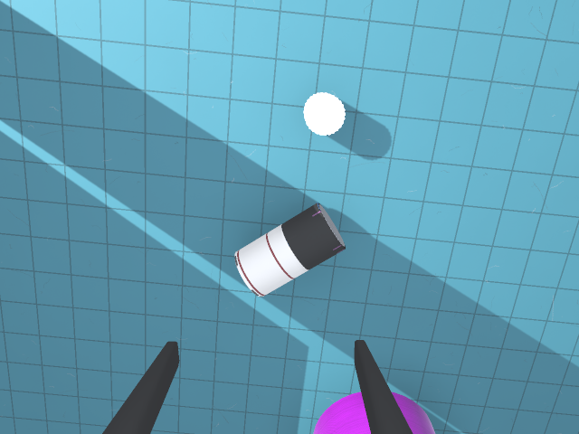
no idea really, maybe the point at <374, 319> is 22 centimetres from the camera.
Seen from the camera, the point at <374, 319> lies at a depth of 30.4 centimetres.
